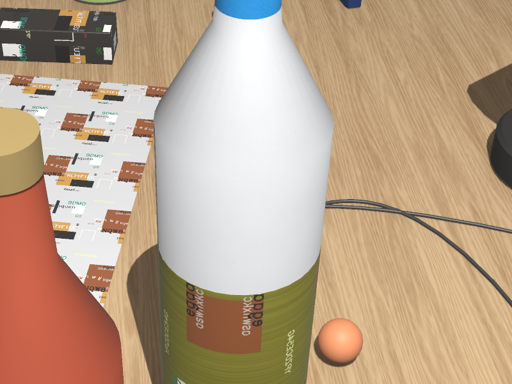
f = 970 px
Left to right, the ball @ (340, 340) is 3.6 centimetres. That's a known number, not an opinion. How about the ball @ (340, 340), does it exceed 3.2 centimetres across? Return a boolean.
True

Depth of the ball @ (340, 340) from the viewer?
77.7 centimetres

